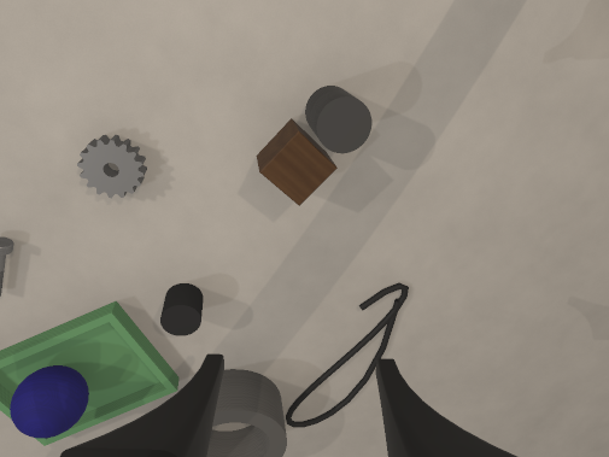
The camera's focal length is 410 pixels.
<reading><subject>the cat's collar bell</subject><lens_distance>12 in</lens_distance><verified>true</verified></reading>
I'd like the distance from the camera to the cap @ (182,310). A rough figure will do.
about 13 in
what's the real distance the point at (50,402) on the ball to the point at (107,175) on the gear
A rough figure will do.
about 7 in
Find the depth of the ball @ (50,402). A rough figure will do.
about 13 in
